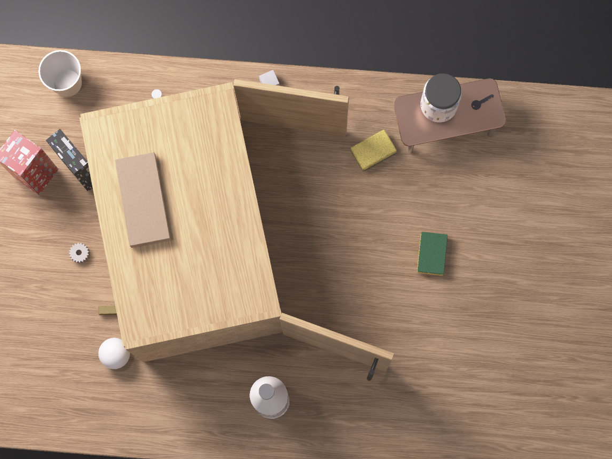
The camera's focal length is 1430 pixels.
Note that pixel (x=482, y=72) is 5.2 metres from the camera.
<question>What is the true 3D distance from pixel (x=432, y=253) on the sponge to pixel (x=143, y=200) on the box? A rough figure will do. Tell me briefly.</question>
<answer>It comes to 0.9 metres.</answer>
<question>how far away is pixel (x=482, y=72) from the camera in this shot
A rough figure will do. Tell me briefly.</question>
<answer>That's given as 5.2 metres.</answer>
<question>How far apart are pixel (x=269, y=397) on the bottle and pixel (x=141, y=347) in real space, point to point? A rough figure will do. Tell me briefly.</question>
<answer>Straight line: 0.4 metres.</answer>
